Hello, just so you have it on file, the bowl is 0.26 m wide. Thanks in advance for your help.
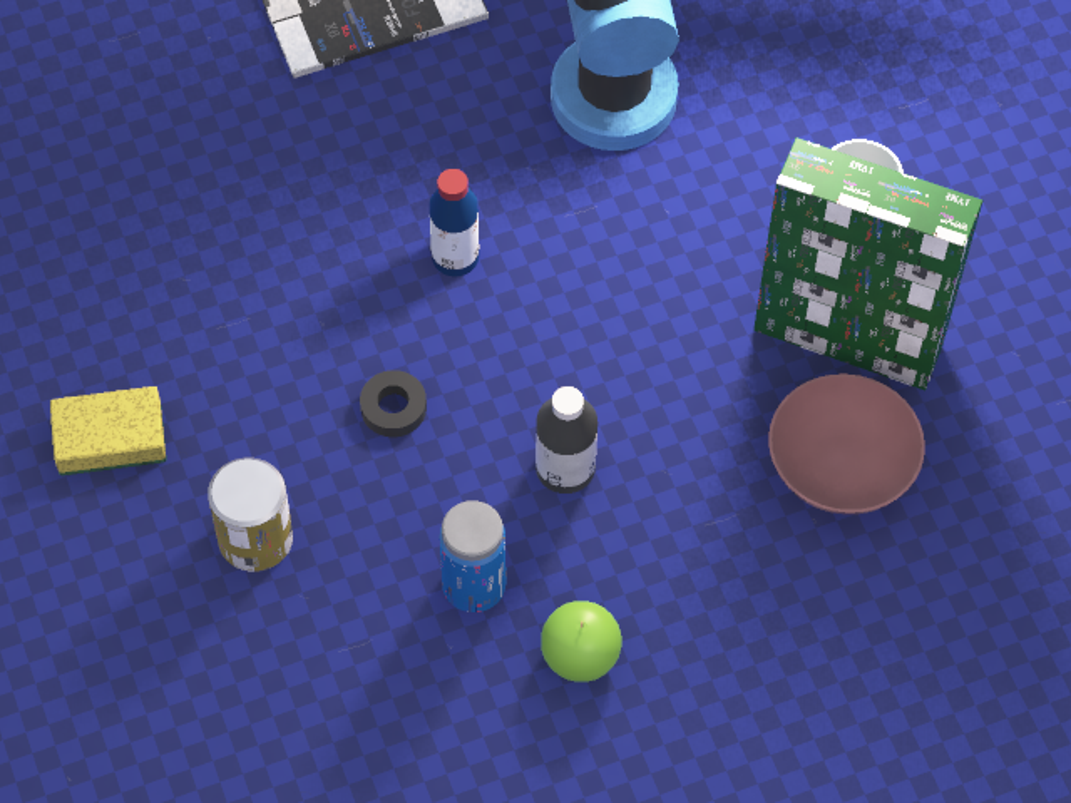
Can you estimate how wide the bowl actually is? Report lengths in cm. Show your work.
Real size ≈ 26.0 cm, as given
There's nothing to calculate: the width is 26.0 cm.
